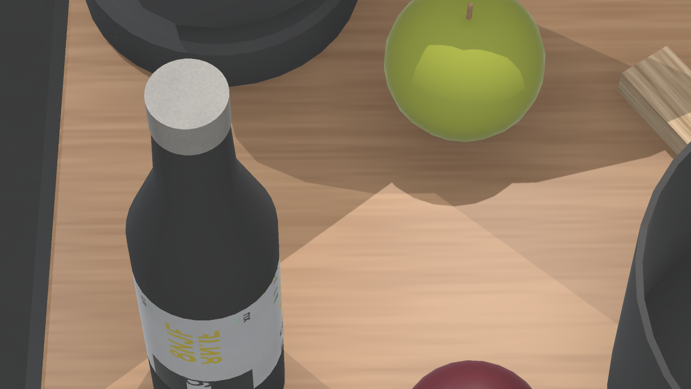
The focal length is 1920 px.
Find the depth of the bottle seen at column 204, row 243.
~72.5 centimeters.

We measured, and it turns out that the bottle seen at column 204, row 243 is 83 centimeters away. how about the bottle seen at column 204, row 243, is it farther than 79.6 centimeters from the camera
Yes.

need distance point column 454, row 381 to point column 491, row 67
~18.4 centimeters.

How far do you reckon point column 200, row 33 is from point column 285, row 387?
~20.7 centimeters.

